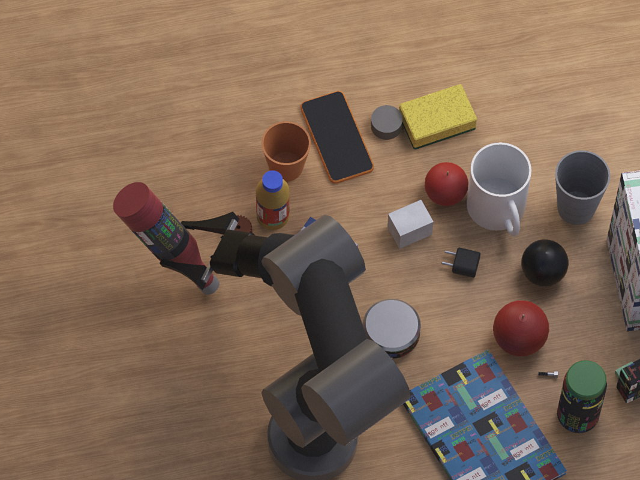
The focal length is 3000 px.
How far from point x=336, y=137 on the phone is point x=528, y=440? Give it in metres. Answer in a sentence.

From point x=336, y=137 on the phone to point x=528, y=440 it is 0.57 m.

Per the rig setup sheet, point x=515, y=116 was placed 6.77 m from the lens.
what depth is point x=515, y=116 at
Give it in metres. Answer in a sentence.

Along the camera's viewing axis, point x=515, y=116 is 6.77 m out.

